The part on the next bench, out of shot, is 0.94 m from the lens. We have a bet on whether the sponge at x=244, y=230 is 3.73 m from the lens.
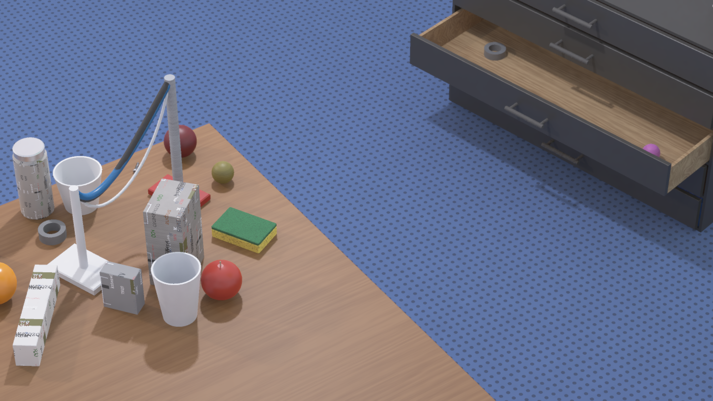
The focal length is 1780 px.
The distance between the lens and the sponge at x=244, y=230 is 3.23 m.
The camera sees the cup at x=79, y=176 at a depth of 3.33 m.
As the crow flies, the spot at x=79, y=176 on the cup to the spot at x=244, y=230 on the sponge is 0.34 m.
